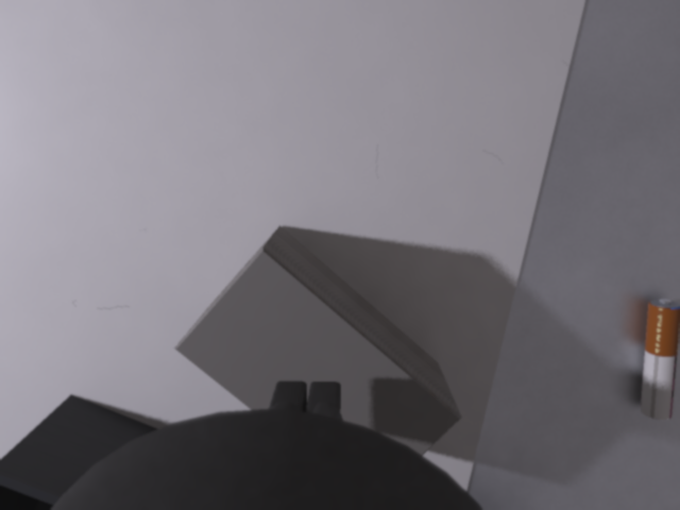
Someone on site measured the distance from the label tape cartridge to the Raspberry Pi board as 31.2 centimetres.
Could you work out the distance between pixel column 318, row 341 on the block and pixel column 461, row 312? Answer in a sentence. It comes to 6.8 centimetres.
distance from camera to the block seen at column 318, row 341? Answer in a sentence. I'd say 15.8 centimetres.
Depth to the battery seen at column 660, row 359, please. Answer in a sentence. It's roughly 19.5 centimetres from the lens.
